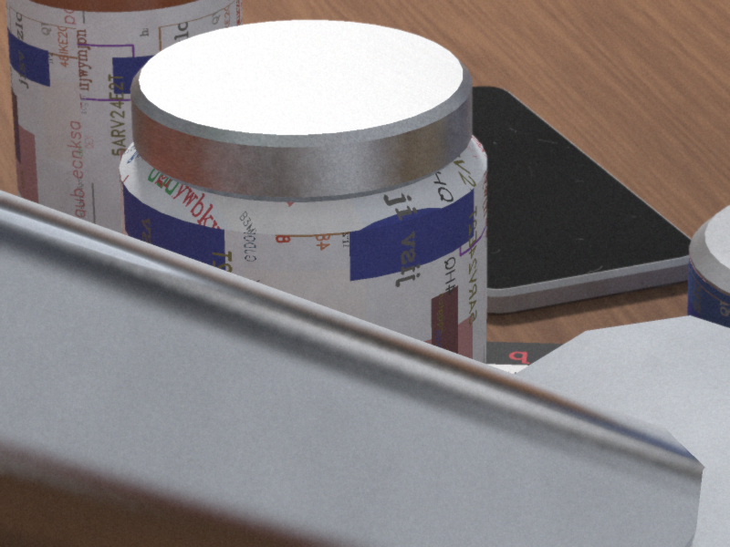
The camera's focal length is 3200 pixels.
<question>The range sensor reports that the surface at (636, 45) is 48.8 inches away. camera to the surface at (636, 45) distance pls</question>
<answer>48.8 inches</answer>
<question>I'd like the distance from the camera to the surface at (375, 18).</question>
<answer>50.1 inches</answer>
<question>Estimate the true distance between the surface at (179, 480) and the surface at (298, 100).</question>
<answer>9.3 inches</answer>
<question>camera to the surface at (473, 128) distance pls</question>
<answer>44.8 inches</answer>
